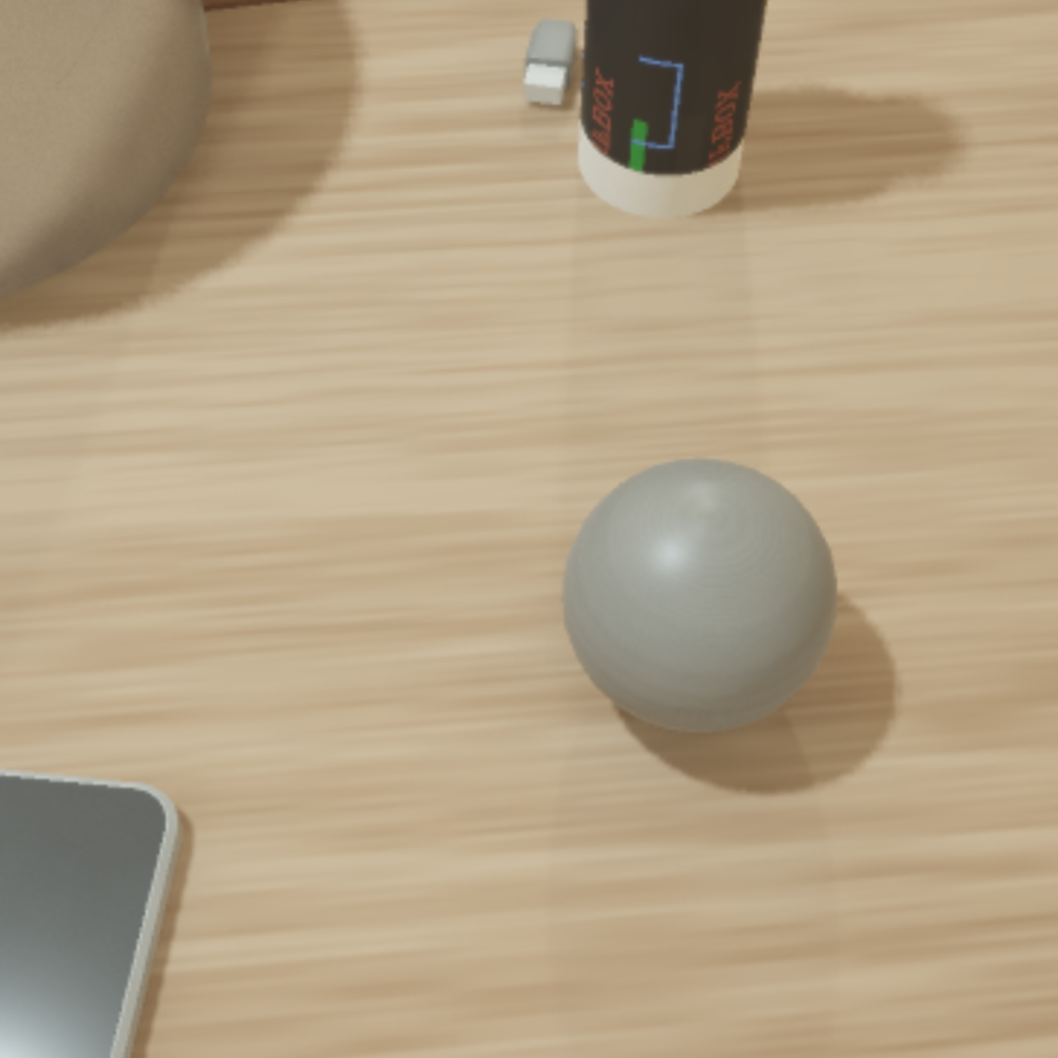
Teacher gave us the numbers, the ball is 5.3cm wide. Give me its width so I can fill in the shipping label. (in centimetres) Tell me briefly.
From what you told me, 5.3cm.
